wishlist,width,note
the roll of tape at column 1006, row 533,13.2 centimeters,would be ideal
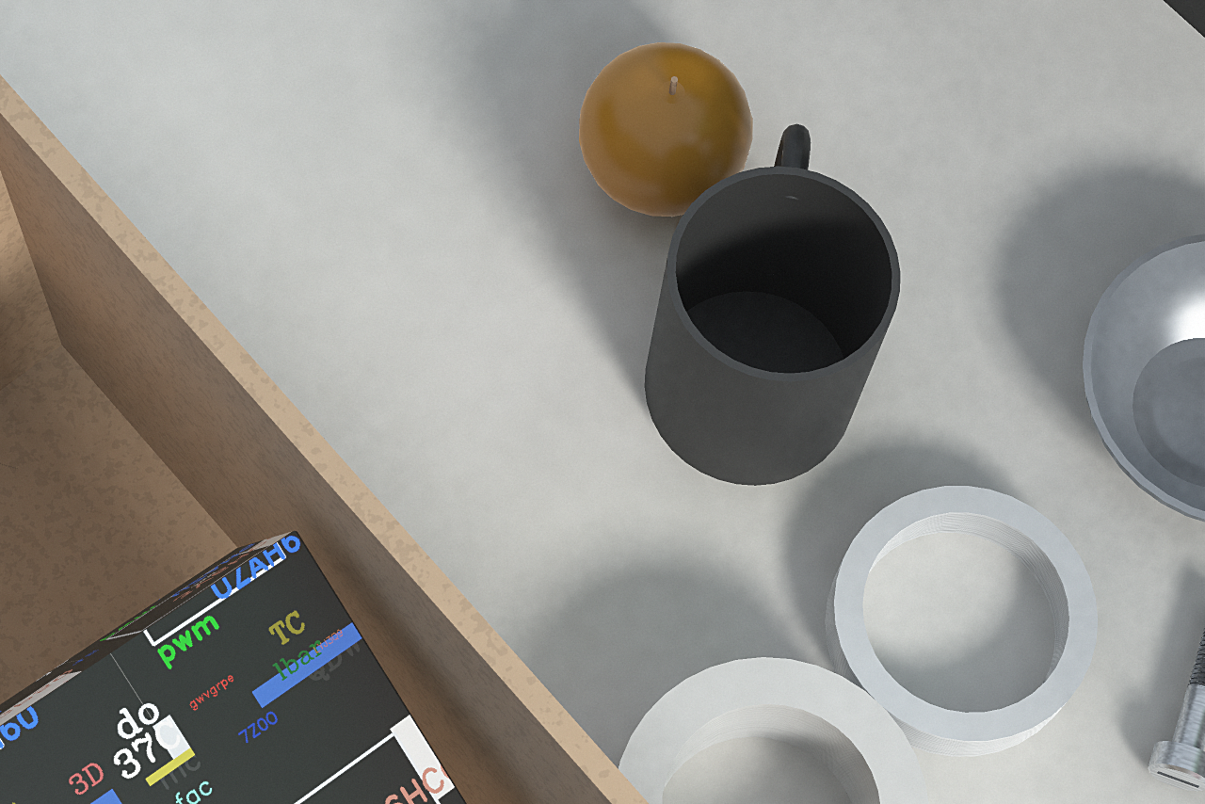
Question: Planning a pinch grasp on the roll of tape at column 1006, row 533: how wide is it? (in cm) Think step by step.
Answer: Distance from the camera ≈ 96.6 cm
Edges: (866, 523), (1060, 709)
Size in pixels = √((1060 − 866)² + (709 − 523)²) = 269 px
Focal length ≈ 2650 px
Real size = distance from the camera × size in pixels ÷ focal length = 96.6 × 269 ÷ 2650 = 9.8 cm
